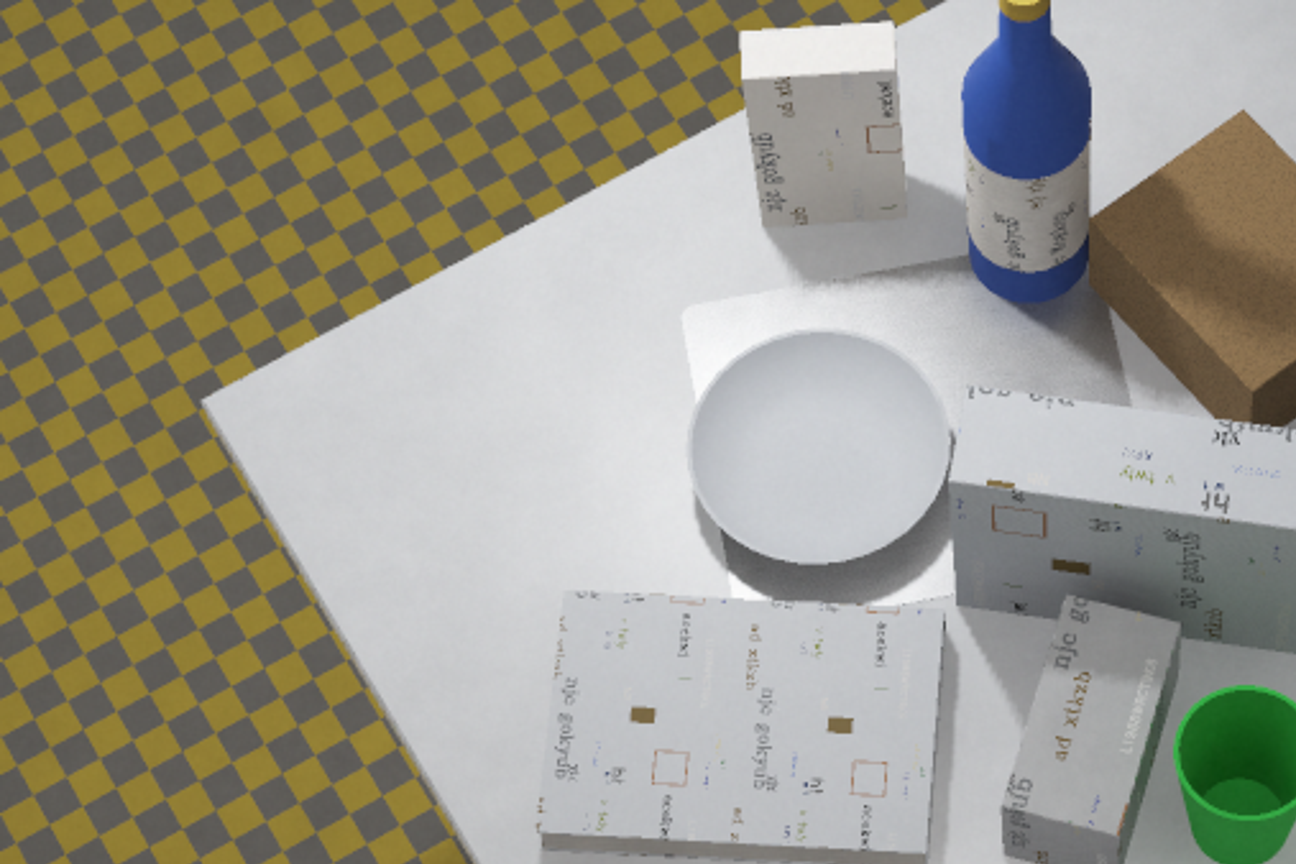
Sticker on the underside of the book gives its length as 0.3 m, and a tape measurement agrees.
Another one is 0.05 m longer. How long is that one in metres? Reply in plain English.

That comes to 0.35 m.

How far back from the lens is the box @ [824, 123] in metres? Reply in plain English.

The depth is 3.15 m.

